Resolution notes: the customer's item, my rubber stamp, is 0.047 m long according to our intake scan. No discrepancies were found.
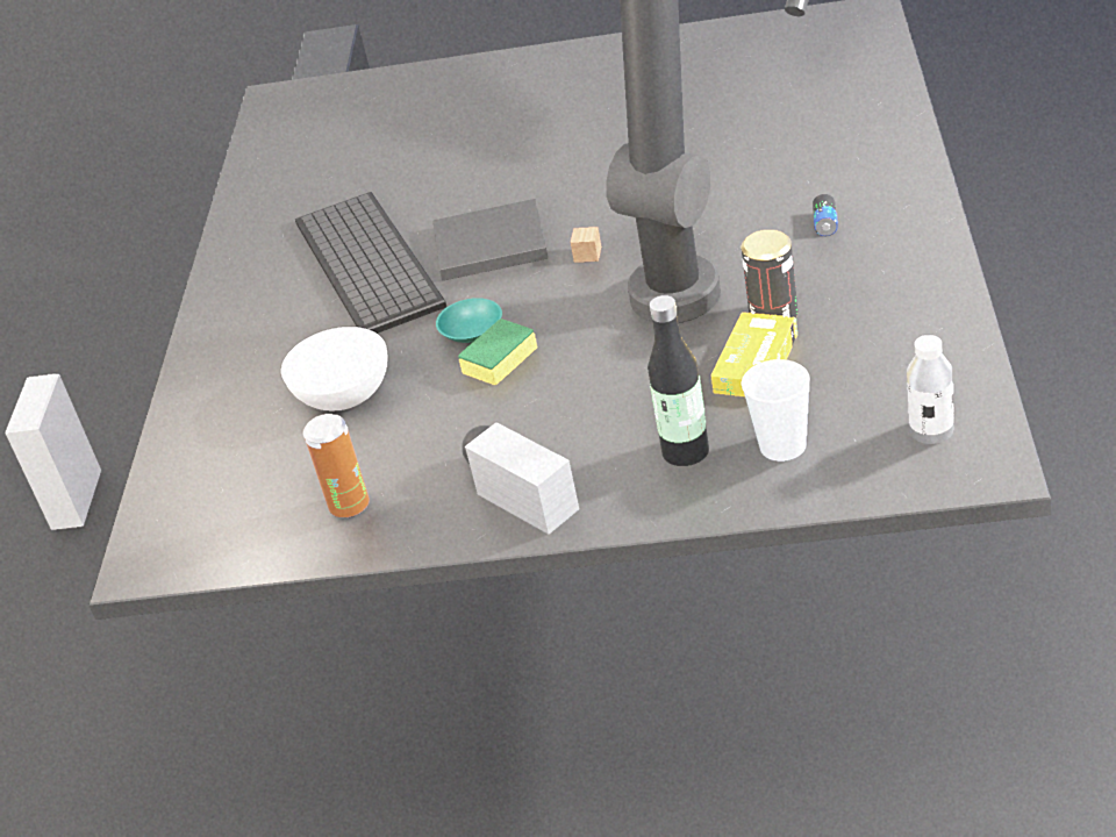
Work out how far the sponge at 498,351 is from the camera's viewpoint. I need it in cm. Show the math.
Physical span ≈ 10.1 cm
Endpoints: (471, 375), (524, 327)
Span in pixels = √((524 − 471)² + (375 − 327)²) = 72 px
Focal length ≈ 1760 px
Distance = focal length × physical span / span in pixels = 1760 × 10.1 / 72 = 246.9 cm
